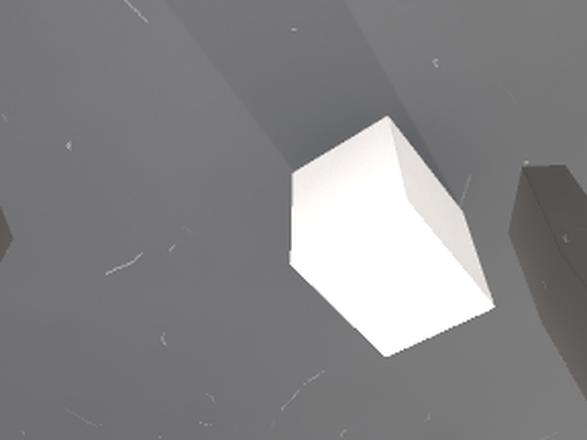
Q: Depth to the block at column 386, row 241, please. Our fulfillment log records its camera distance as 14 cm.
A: 14 cm
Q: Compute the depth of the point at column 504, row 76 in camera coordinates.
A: 15.5 cm
